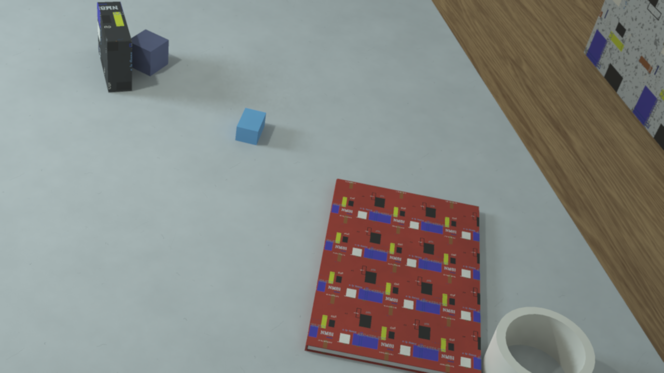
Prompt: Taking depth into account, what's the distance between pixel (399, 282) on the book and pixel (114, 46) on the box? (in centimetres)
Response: 44.3 cm

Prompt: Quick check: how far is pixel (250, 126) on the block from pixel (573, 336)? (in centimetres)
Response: 44 cm

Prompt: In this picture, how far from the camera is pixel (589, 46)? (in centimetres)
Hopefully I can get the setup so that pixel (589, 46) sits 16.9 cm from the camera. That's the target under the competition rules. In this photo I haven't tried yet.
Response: 264.4 cm

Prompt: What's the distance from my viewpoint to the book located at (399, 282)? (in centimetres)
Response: 88.3 cm

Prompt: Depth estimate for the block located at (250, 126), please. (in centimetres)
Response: 101.9 cm

